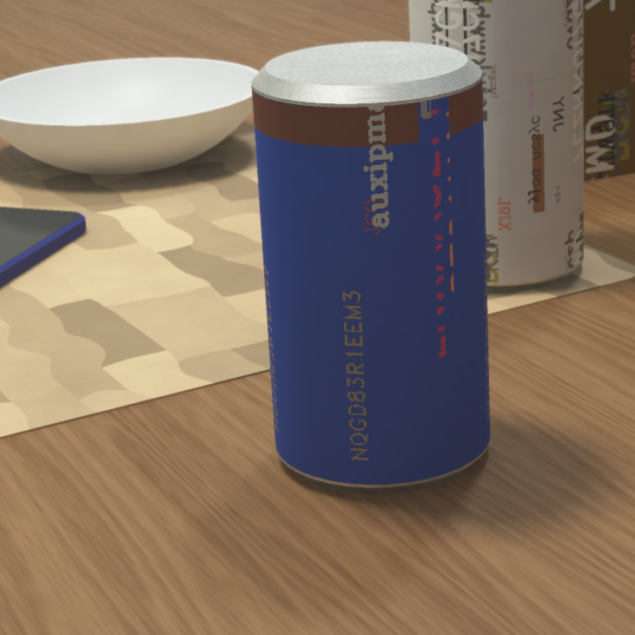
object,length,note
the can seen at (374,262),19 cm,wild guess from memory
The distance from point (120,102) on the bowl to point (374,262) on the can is 46.8 cm.
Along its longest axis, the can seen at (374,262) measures 13.3 cm.
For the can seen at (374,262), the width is 6.4 cm.
